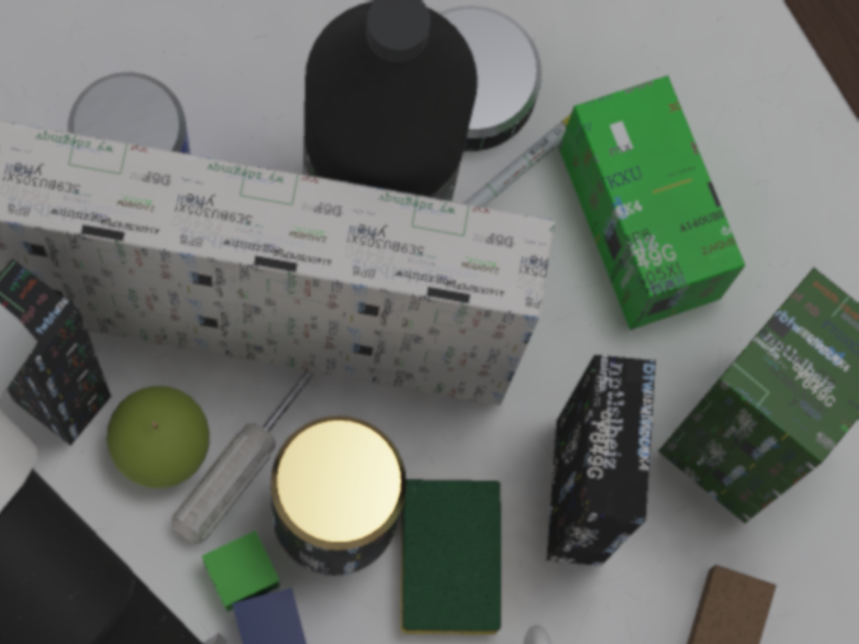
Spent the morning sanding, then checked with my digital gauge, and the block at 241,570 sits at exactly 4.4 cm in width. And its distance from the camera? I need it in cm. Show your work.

Real size = 4.4 cm, as given
Opposite edges: (213, 584), (268, 558)
Size in pixels = sqrt((268 - 213)^2 + (584 - 558)^2) = 61 px
Focal length: about 2170 px
Depth = focal length * real size / size in pixels = 2170 * 4.4 / 61 = 156.5 cm
